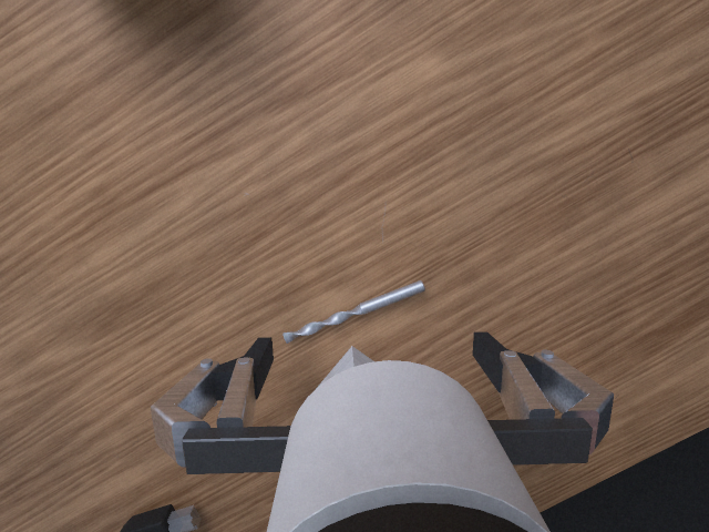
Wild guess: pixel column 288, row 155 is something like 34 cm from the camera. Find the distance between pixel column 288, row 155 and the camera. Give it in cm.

I'd say 19.1 cm.

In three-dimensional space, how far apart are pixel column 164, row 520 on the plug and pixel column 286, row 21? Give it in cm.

It comes to 28.2 cm.

